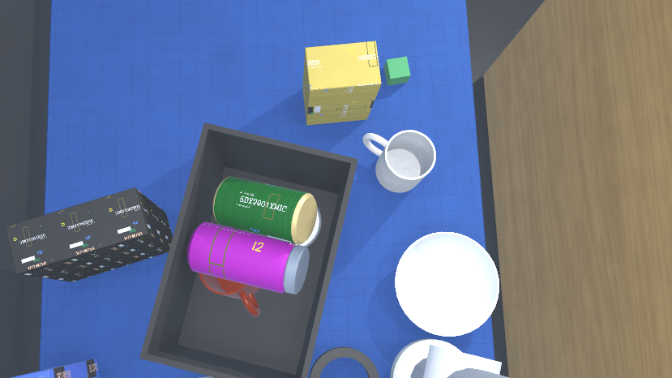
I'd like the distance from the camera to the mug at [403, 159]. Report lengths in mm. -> Around 1043 mm.
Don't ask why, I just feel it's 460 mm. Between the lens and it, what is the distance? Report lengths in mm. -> Around 1043 mm.
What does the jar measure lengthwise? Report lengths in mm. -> Around 154 mm.
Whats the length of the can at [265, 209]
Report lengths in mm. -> Around 132 mm.
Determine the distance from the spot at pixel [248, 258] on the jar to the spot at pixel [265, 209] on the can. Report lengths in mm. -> Around 66 mm.
